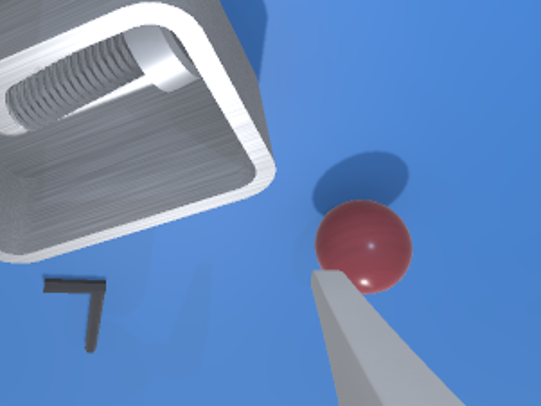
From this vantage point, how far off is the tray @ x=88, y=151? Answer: In camera coordinates, the tray @ x=88, y=151 has a depth of 21.3 centimetres.
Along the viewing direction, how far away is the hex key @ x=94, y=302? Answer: The depth at the hex key @ x=94, y=302 is 30.4 centimetres.
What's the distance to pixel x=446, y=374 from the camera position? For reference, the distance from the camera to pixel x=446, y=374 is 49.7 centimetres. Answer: The camera is separated from pixel x=446, y=374 by 49.7 centimetres.
